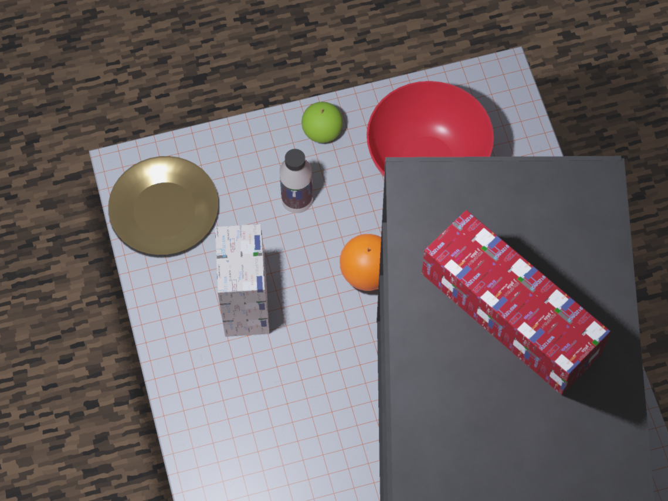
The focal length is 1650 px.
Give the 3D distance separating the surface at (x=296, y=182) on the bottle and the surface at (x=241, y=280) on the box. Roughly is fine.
0.2 meters

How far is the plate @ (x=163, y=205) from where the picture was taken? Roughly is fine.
2.5 meters

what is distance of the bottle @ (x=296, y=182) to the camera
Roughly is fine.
2.4 meters

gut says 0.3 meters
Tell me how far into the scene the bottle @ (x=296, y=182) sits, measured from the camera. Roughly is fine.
2.4 meters

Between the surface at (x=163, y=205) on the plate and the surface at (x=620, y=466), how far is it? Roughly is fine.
1 meter

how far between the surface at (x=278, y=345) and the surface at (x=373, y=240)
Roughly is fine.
0.2 meters

